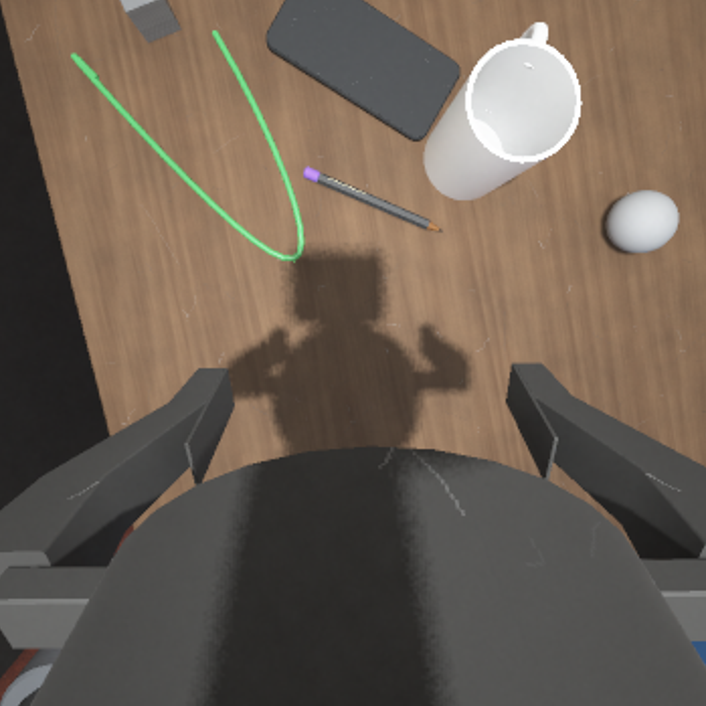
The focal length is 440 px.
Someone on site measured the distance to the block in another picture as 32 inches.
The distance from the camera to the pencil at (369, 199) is 14 inches.
